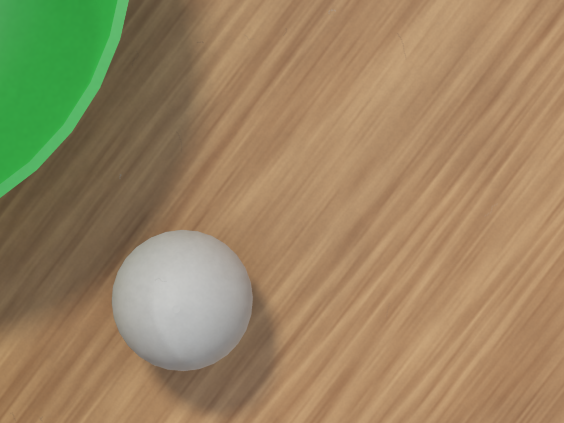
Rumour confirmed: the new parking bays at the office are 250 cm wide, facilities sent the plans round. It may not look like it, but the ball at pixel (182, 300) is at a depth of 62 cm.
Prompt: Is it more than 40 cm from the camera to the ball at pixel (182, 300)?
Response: yes

